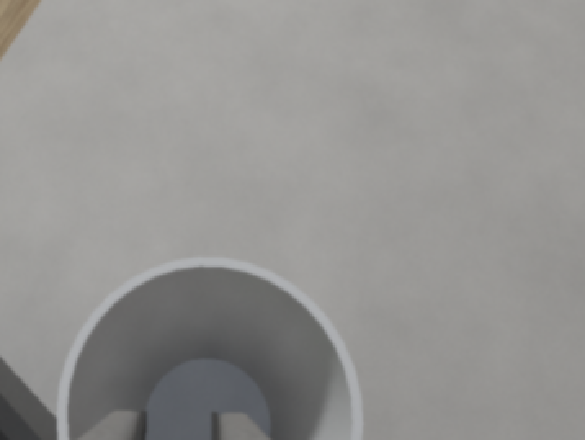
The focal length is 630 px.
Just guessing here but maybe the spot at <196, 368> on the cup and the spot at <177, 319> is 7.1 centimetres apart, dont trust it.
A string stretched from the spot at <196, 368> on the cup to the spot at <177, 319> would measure 6.3 centimetres.
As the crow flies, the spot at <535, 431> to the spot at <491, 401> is 2.1 centimetres.
